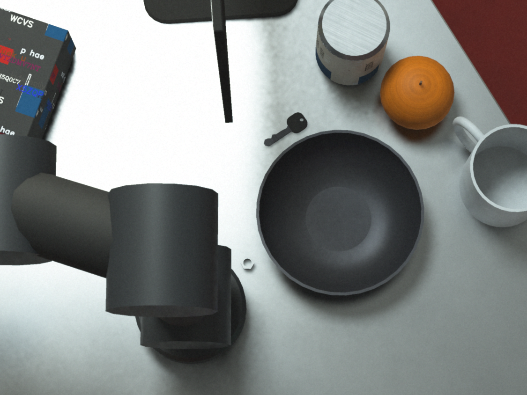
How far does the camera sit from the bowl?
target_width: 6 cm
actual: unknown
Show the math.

True size: about 17.4 cm
Endpoints: (256, 212), (423, 212)
Size in the image = 423 - 256 = 167 px
Focal length: about 1590 px
Distance = focal length * true size / size in the image = 1590 * 17.4 / 167 = 165.7 cm
